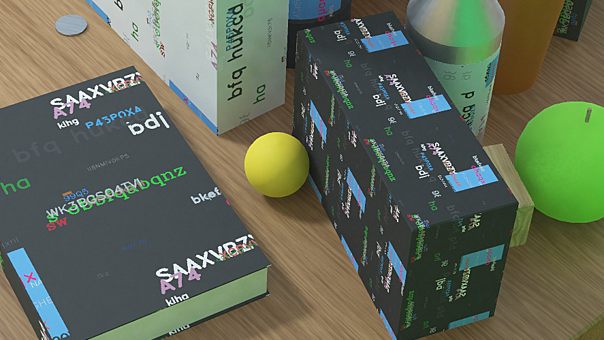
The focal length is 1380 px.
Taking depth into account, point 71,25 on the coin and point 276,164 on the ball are 21.6 centimetres apart.
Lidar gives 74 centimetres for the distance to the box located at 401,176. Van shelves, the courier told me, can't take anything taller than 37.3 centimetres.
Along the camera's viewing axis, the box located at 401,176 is 74 centimetres out.
